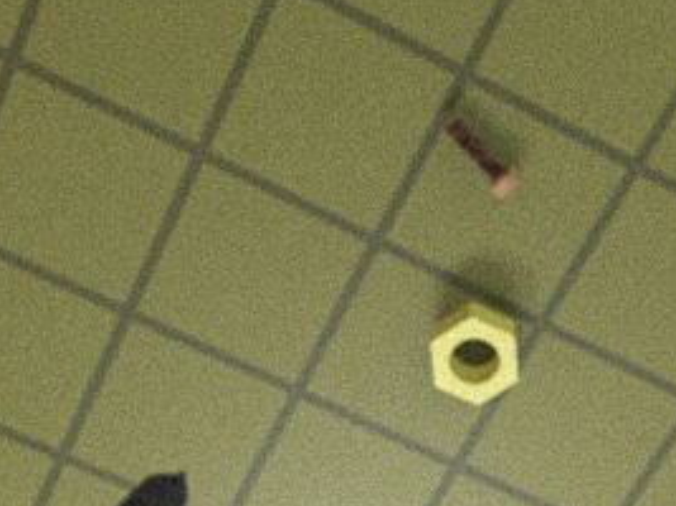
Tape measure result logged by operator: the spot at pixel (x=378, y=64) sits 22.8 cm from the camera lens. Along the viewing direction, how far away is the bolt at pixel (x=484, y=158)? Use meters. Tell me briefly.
It's 0.225 m away.
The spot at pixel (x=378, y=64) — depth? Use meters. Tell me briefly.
I'll go with the given 0.228 m.
